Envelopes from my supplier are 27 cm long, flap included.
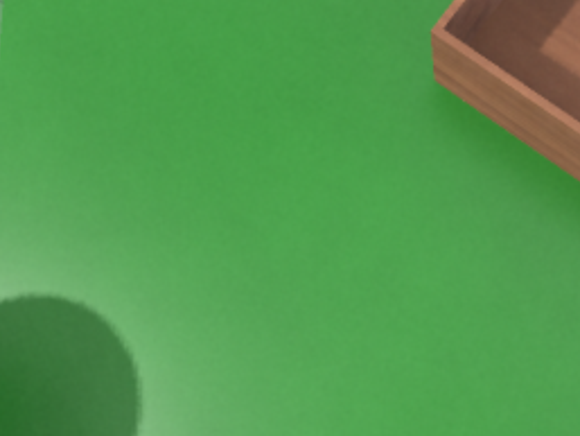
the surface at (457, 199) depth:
32.1 cm
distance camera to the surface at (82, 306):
33.7 cm
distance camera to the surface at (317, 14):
34.4 cm
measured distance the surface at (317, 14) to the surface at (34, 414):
17.3 cm
